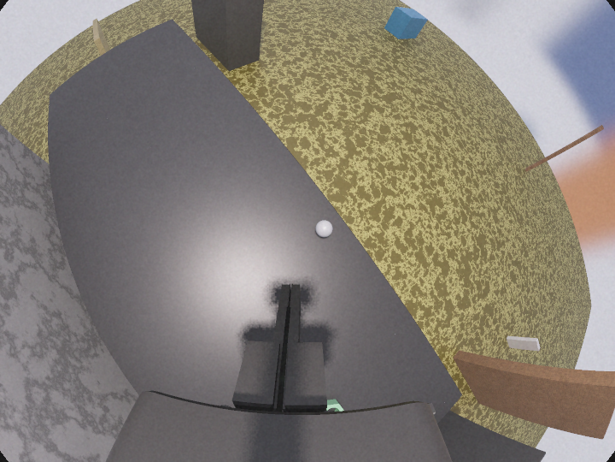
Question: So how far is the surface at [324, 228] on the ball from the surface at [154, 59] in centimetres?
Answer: 67.2

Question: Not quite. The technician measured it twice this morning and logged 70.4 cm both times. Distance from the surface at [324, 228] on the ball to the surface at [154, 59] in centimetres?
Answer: 70.4

